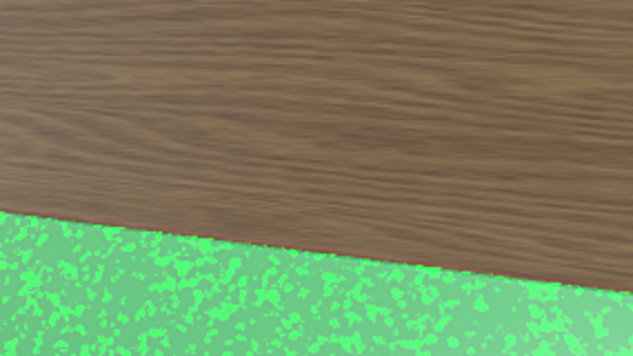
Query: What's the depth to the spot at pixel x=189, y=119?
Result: 1360 mm.
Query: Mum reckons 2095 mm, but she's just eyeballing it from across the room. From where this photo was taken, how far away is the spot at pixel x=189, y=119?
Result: 1360 mm.
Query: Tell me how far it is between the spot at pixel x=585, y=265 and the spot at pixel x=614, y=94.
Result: 253 mm.
